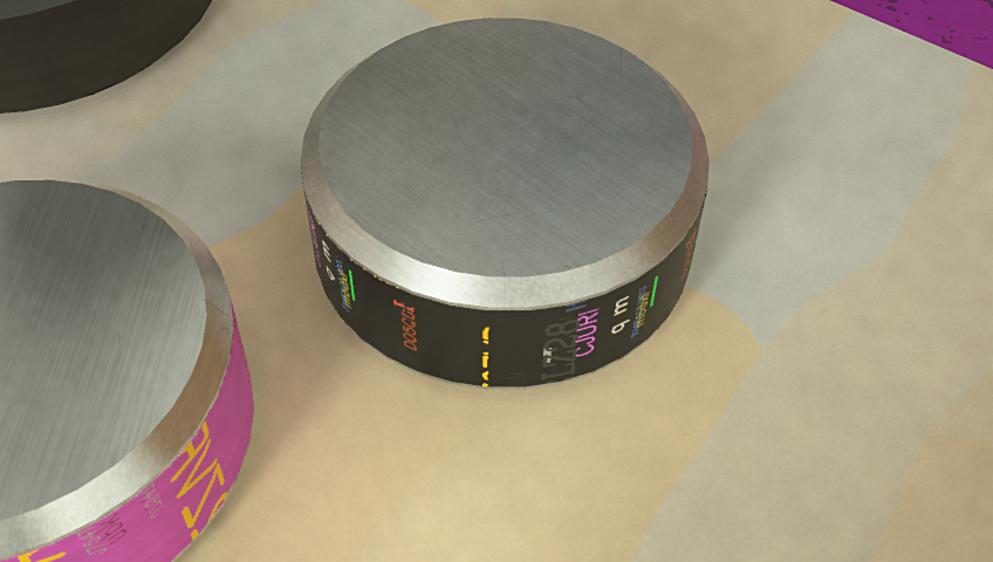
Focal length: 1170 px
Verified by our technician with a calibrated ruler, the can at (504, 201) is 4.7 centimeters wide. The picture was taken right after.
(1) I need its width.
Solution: That's given as 4.7 centimeters.
